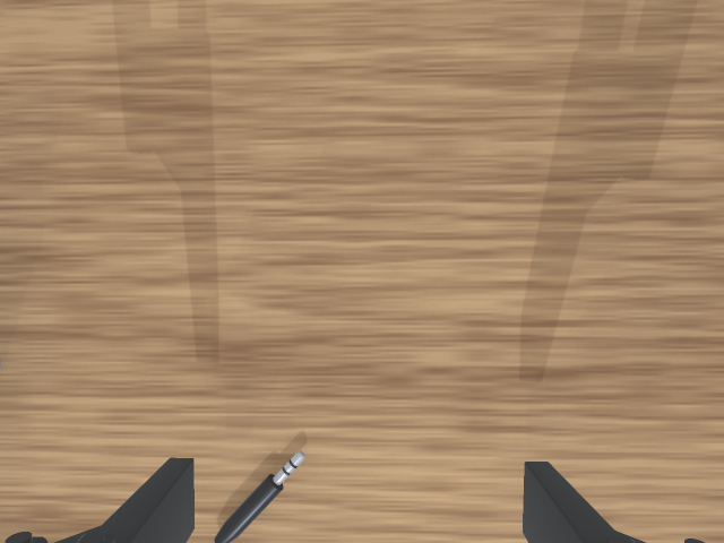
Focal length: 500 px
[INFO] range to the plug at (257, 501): 17.3 cm.
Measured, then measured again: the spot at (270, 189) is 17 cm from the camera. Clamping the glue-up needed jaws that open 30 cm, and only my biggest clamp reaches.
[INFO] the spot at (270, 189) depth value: 17 cm.
